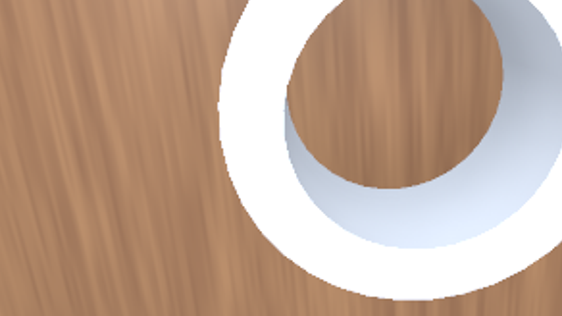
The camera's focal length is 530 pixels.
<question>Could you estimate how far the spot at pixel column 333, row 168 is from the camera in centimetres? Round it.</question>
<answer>19</answer>
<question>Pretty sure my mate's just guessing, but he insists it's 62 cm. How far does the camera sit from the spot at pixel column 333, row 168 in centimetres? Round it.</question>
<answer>19</answer>
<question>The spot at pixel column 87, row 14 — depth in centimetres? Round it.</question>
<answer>18</answer>
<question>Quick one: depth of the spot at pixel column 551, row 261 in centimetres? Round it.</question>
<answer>20</answer>
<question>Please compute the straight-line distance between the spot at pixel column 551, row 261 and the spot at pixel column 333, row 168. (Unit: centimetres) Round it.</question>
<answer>10</answer>
